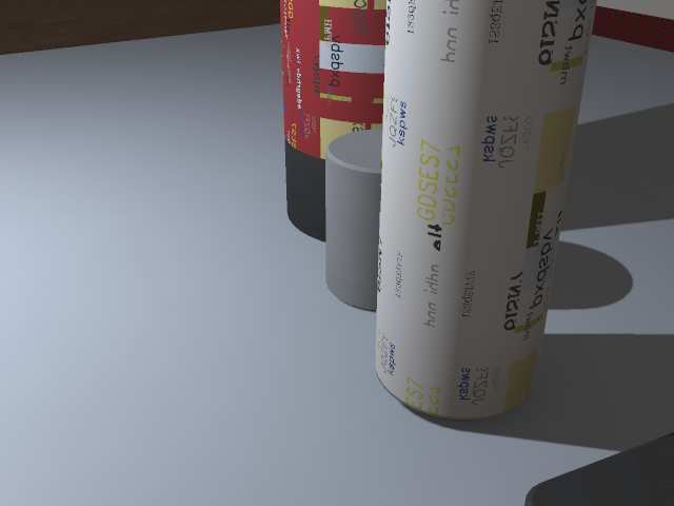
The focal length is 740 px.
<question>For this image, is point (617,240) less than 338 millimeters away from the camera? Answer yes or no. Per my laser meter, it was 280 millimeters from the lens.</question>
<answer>Yes</answer>
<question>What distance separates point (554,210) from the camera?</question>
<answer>165 millimeters</answer>
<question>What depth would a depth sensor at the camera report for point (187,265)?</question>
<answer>262 millimeters</answer>
